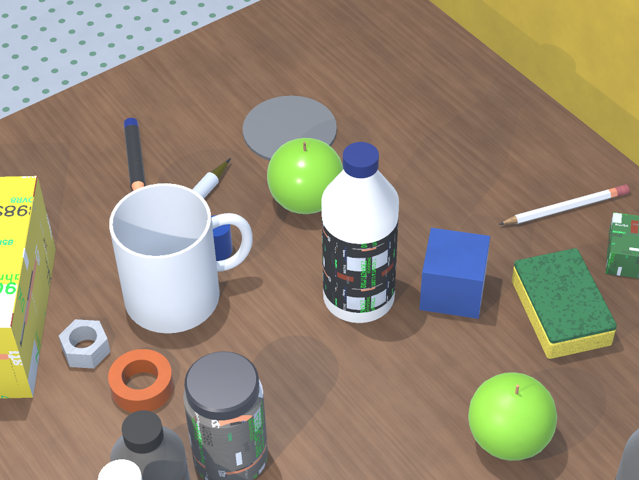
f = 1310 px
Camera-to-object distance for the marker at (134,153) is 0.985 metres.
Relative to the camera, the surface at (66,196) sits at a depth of 0.972 metres.
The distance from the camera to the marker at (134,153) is 0.985 metres.
